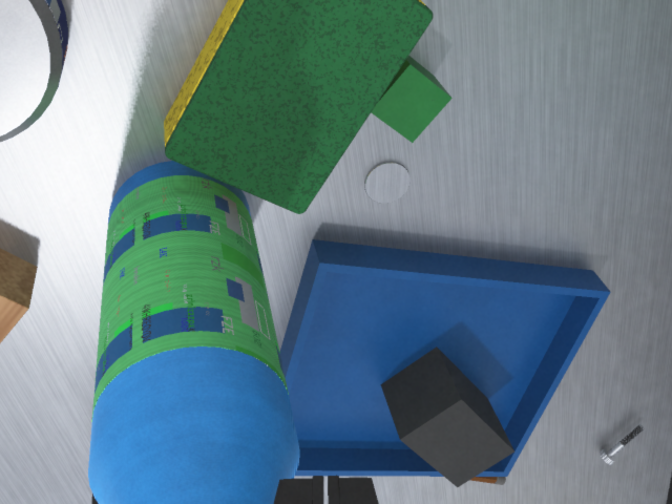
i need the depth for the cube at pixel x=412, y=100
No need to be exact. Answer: approx. 33 cm
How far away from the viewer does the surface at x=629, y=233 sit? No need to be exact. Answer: approx. 44 cm
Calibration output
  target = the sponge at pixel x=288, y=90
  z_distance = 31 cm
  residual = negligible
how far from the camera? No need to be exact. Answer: 31 cm
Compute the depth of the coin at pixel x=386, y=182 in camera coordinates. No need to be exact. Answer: approx. 38 cm
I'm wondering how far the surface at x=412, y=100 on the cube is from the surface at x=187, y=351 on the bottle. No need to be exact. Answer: approx. 15 cm
